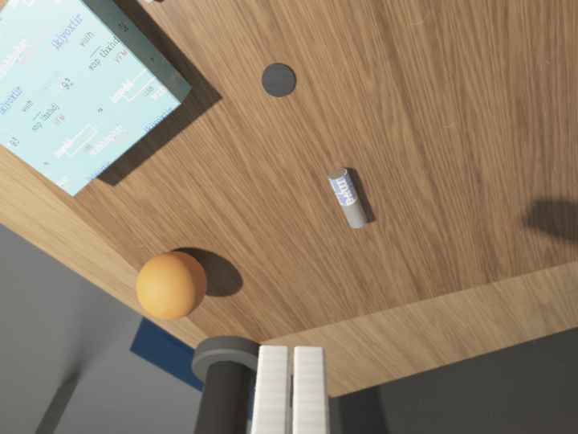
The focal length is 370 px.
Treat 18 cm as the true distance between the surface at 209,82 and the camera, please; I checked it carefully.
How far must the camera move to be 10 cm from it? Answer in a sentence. That comes to 8 cm.
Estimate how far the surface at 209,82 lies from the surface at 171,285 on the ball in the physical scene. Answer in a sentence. The Euclidean distance from the surface at 171,285 on the ball to the surface at 209,82 measures 11.9 cm.
